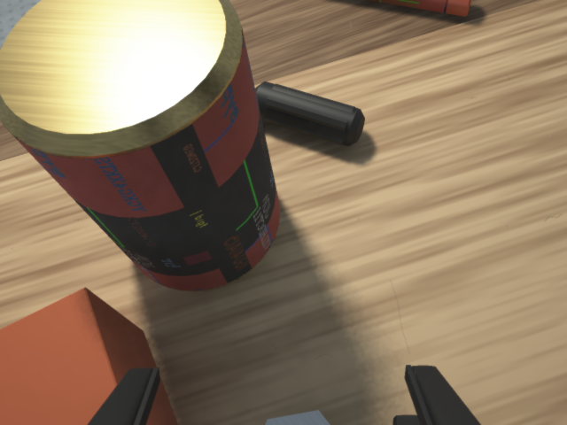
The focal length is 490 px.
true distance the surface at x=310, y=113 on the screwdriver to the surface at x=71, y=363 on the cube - 149 mm.
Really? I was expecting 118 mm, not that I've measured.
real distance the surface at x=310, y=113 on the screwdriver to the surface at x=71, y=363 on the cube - 149 mm.
